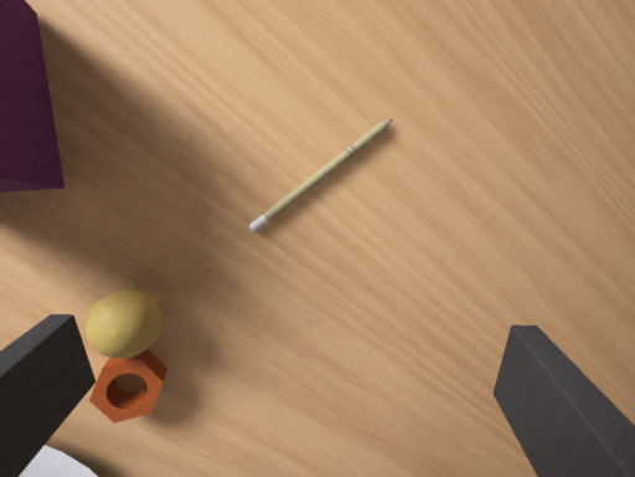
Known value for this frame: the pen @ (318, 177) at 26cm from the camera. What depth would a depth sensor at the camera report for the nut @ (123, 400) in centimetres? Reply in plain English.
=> The nut @ (123, 400) is at a depth of 23.1cm.
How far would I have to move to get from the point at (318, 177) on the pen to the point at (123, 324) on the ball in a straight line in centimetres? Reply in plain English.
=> A string stretched from the point at (318, 177) on the pen to the point at (123, 324) on the ball would measure 16.1cm.
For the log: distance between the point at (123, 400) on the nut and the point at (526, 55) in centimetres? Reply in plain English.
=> Between the point at (123, 400) on the nut and the point at (526, 55), the distance is 43.5cm.
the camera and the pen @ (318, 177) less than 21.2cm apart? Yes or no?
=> No.
